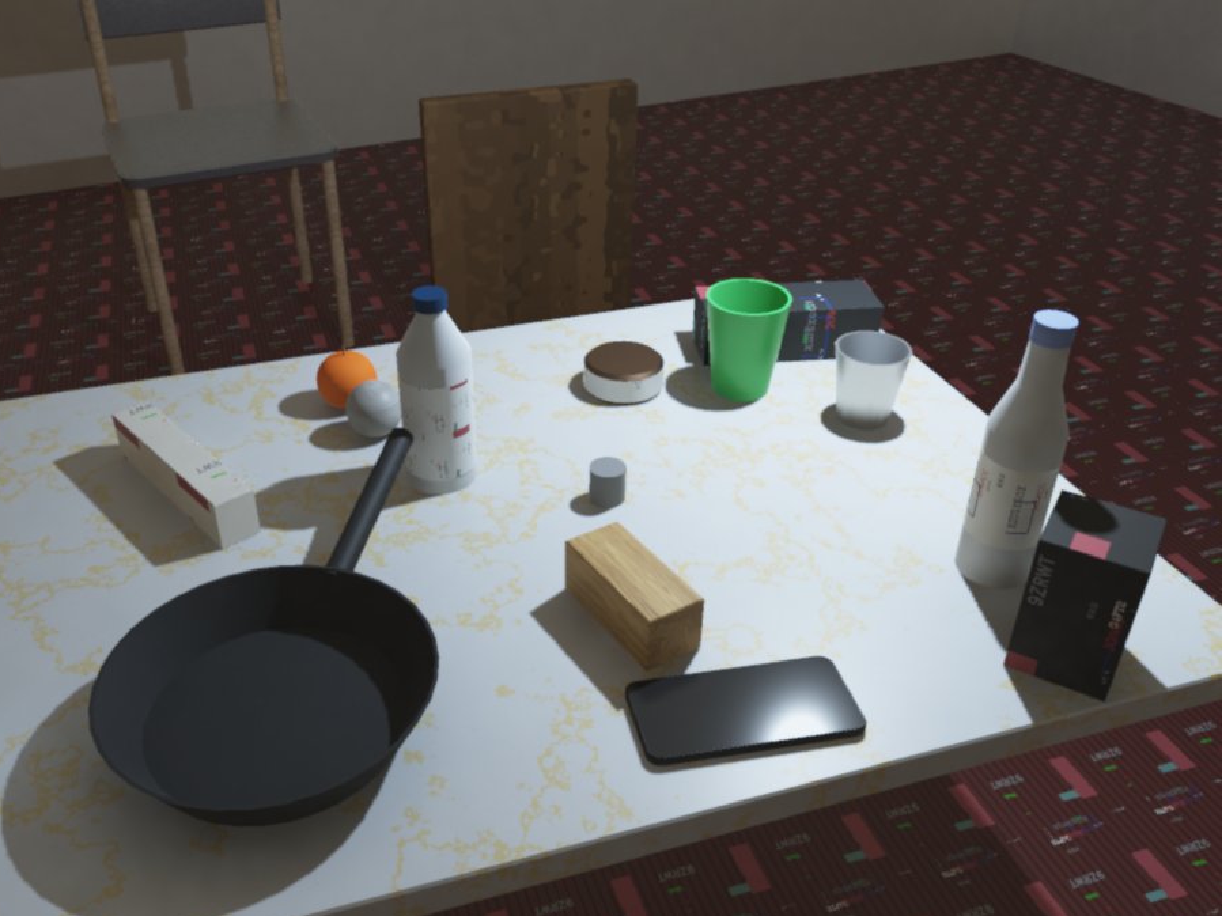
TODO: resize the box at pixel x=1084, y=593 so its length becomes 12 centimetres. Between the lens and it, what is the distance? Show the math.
Real size ≈ 13.8 cm
Edge pixels: (1053, 682), (1112, 505)
Size in the image = √((1112 − 1053)² + (682 − 505)²) = 187 px
Focal length ≈ 1140 px
Distance from the camera = focal length × real size ÷ size in the image = 1140 × 13.8 ÷ 187 = 84.1 cm
